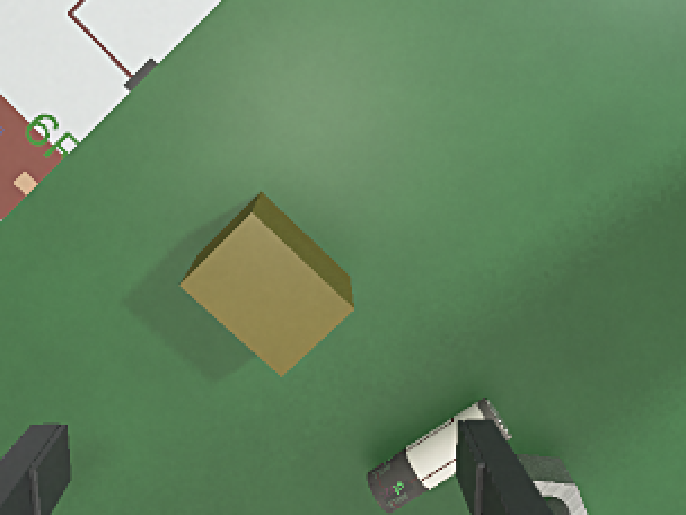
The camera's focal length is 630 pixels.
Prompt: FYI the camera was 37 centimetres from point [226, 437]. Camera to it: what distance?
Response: 37 centimetres

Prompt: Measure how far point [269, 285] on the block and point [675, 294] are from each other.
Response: 22.2 centimetres

